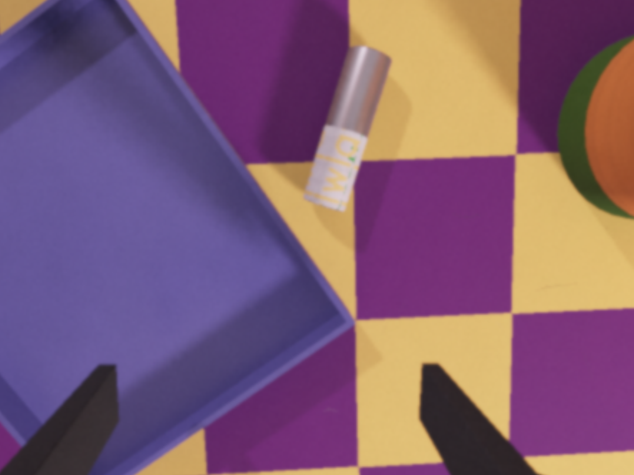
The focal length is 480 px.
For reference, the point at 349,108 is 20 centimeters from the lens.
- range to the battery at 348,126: 20 centimeters.
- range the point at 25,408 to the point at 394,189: 20 centimeters.
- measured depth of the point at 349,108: 20 centimeters.
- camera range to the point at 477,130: 23 centimeters.
